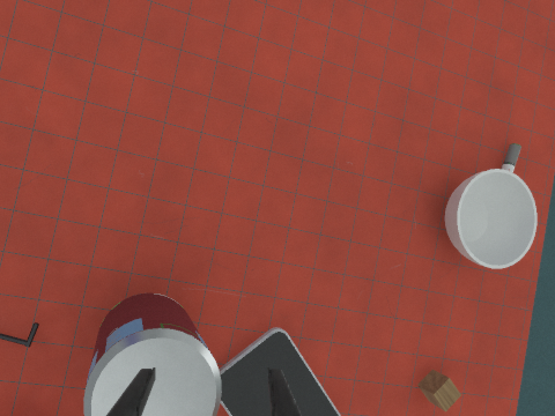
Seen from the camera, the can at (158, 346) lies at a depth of 0.218 m.
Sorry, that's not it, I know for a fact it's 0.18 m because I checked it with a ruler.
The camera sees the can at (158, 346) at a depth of 0.18 m.
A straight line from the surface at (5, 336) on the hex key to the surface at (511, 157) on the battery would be 0.394 m long.
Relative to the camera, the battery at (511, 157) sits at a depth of 0.361 m.
